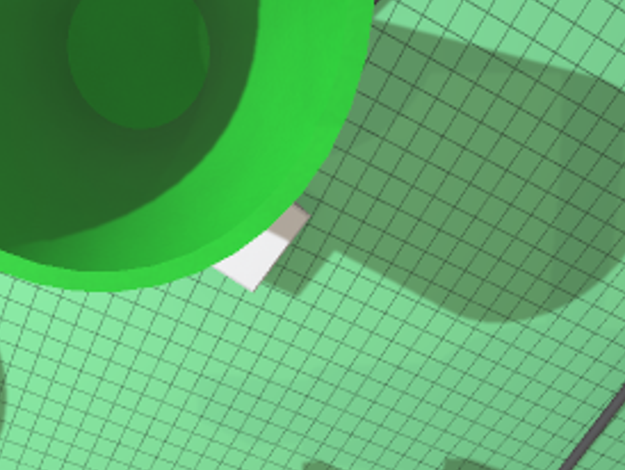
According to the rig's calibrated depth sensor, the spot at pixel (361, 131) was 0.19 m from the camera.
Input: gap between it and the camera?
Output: 0.19 m.
